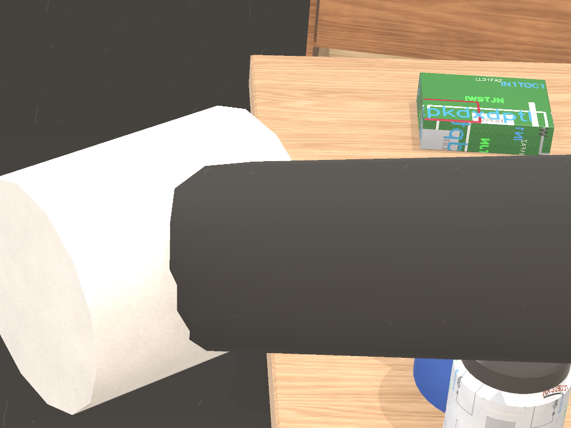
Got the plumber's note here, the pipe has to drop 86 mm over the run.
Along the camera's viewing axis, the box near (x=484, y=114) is 1376 mm out.
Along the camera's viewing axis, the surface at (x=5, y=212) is 526 mm out.
